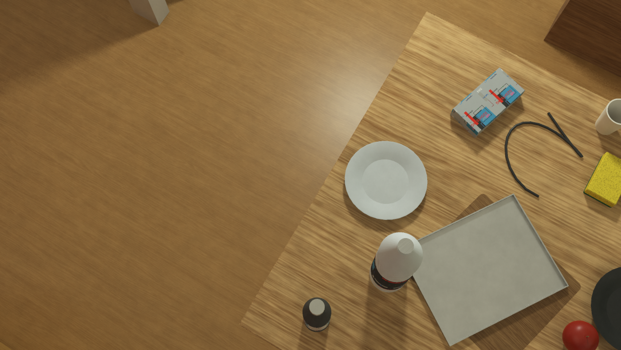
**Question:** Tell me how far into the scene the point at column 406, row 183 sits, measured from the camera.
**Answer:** 1.58 m

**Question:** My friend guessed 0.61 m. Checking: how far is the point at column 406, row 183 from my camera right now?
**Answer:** 1.58 m

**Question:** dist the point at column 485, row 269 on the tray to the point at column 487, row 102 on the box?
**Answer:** 0.41 m

